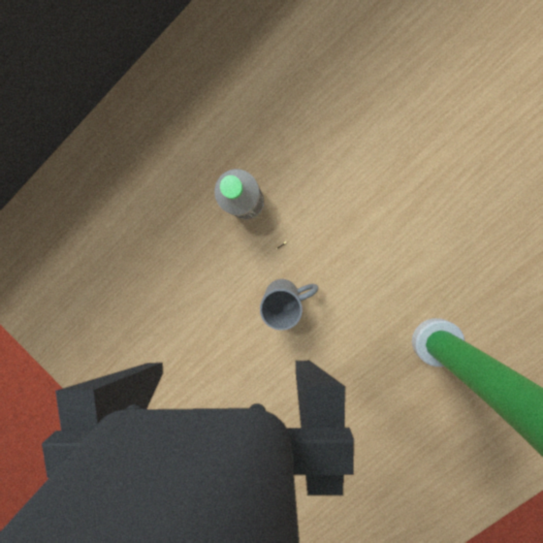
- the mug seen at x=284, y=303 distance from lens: 55 cm
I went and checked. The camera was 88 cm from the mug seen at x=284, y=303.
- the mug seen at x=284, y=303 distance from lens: 88 cm
